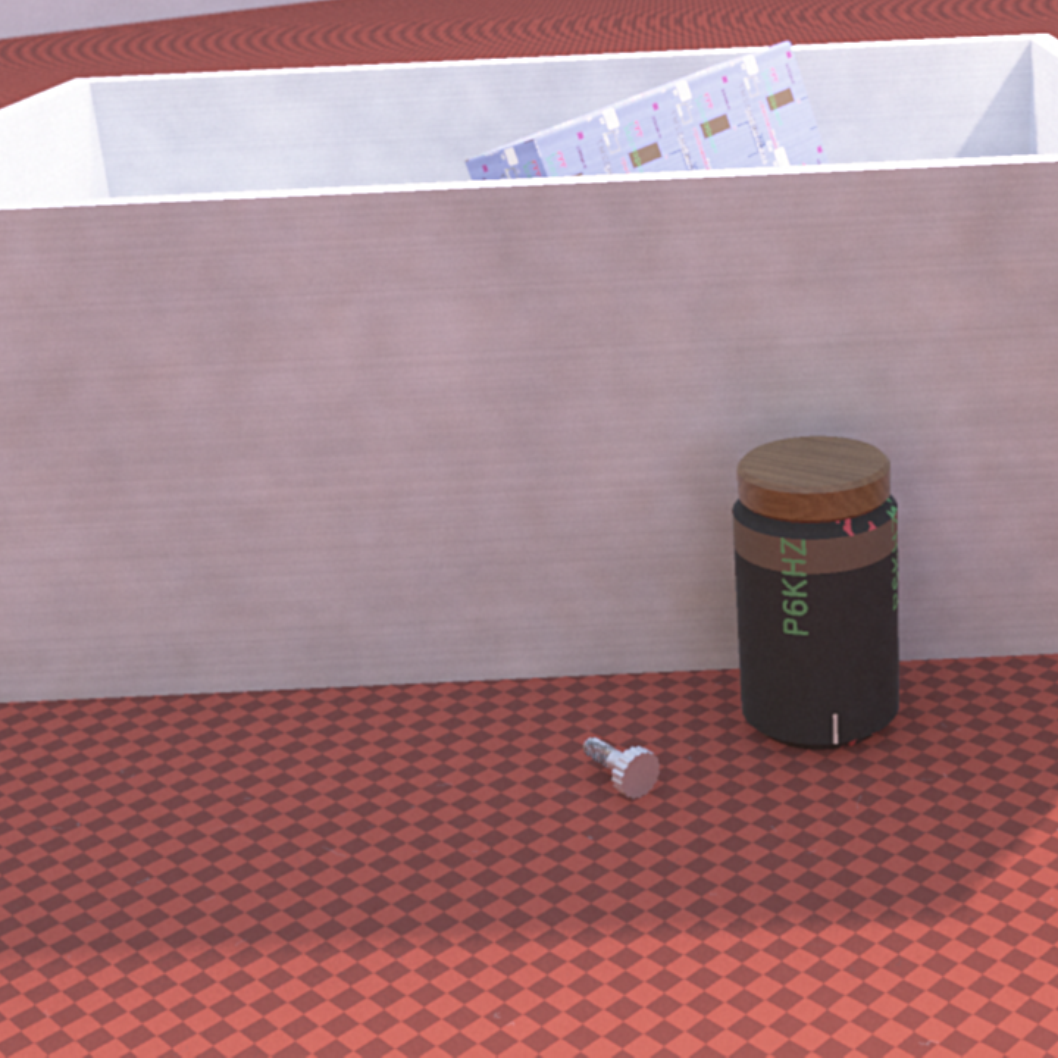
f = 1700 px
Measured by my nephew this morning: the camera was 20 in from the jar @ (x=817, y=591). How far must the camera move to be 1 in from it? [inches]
19 in

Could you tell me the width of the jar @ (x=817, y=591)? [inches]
1.9 in

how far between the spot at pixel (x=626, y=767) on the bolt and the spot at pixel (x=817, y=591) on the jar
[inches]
3 in

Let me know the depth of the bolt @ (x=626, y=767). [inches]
19.9 in

